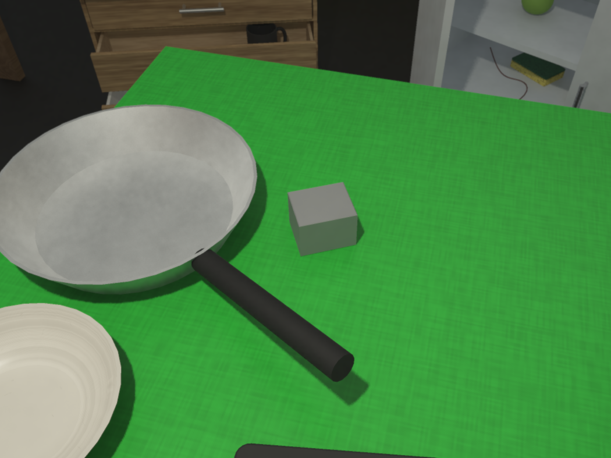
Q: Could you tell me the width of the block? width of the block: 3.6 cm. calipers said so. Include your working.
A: True size = 3.6 cm, as given
Answer: 3.6 cm
